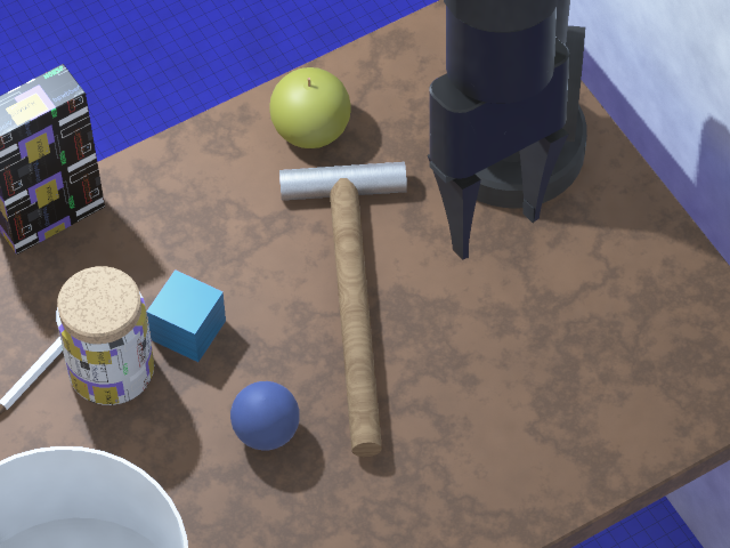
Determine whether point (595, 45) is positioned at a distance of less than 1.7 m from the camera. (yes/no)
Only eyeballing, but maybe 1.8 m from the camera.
No

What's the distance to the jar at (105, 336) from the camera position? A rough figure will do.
About 1.9 m

